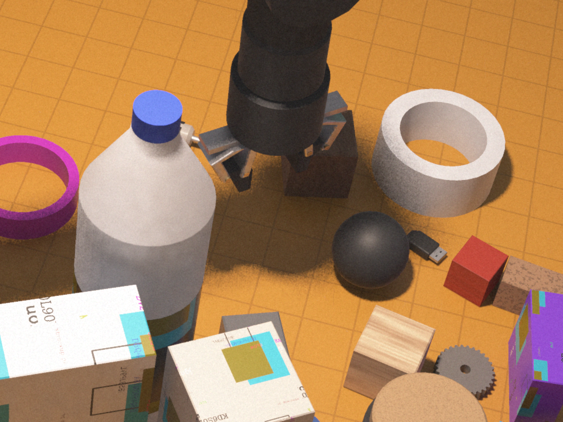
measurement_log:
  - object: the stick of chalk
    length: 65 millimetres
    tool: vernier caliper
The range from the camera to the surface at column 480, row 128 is 1370 millimetres.
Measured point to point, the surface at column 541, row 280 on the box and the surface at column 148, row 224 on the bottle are 419 millimetres apart.
